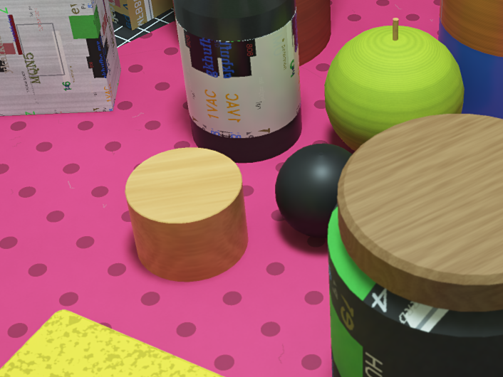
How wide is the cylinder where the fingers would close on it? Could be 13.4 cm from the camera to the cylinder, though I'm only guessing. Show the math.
Distance ≈ 40.2 cm
Endpoints: (131, 220), (244, 208)
Span in pixels = sqrt((244 - 131)^2 + (220 - 208)^2) = 114 px
Focal length ≈ 1000 px
Actual span = distance * span in pixels / focal length = 40.2 * 114 / 1000 = 4.6 cm
